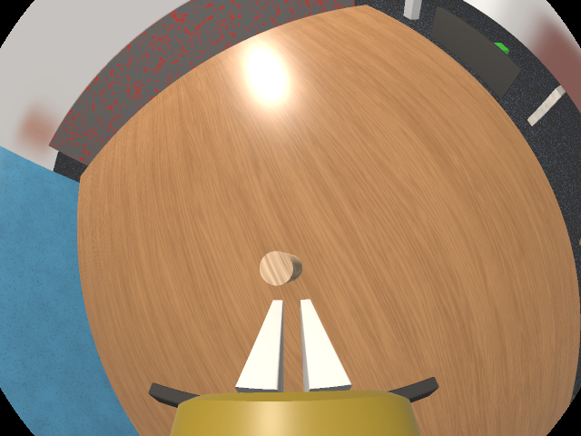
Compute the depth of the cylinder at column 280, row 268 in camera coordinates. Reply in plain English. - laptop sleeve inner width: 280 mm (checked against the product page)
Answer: Looks like 160 mm.
